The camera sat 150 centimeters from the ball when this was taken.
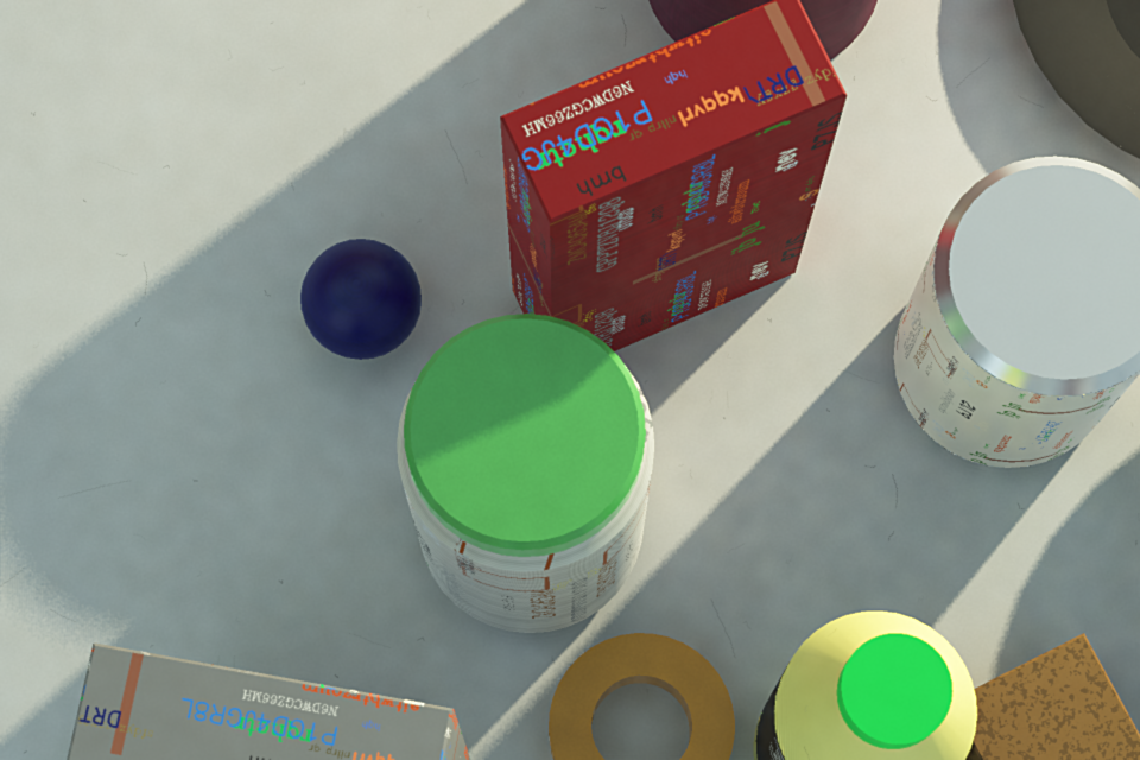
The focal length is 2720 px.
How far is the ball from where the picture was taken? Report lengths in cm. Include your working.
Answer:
Distance ≈ 150.0 cm (from the question)
So the depth is 150.0 cm.
